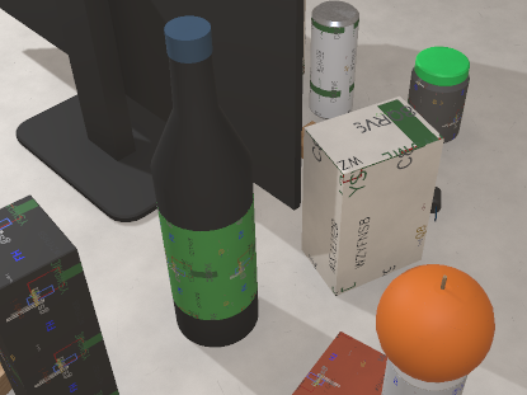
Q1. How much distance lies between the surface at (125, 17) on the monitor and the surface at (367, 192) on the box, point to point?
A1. approximately 288 mm

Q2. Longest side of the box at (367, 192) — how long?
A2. approximately 171 mm

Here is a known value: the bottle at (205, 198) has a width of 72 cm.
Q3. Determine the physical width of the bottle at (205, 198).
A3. Roughly 72 mm. The 72 cm figure must have the wrong number or unit.

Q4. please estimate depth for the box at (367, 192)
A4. approximately 635 mm

